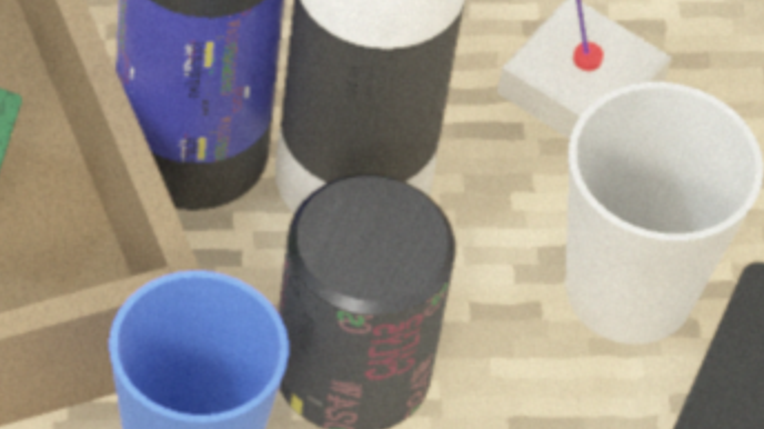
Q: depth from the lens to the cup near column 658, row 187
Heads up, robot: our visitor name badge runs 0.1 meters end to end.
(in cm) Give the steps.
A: Real size ≈ 12.0 cm
Edge pixels: (578, 314), (704, 94)
Size in the image = √((704 - 578)² + (314 - 94)²) = 254 px
Focal length ≈ 3260 px
Depth = focal length × real size / size in the image = 3260 × 12.0 / 254 = 154.0 cm
